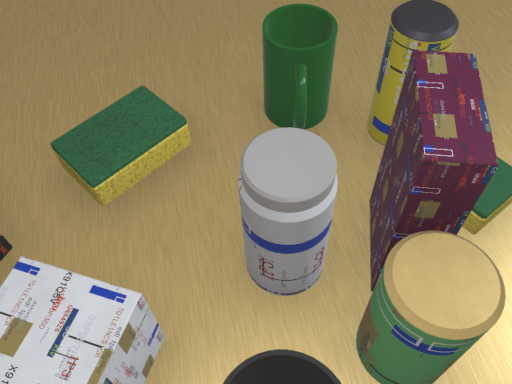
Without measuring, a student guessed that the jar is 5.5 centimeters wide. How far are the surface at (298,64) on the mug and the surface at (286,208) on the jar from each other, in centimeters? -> 18.6 centimeters
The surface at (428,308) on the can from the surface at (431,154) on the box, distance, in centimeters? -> 8.2 centimeters
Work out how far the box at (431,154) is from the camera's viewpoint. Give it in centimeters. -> 25.8 centimeters
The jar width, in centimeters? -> 6 centimeters
